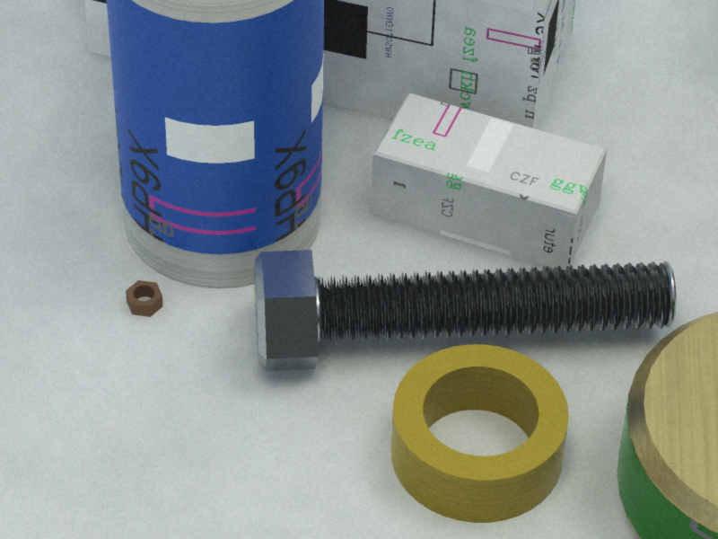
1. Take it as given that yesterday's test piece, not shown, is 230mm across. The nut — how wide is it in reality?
About 10mm.
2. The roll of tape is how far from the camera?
The depth is 617mm.
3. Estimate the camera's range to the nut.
Its depth is about 683mm.
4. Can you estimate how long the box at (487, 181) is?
71mm, roughly.
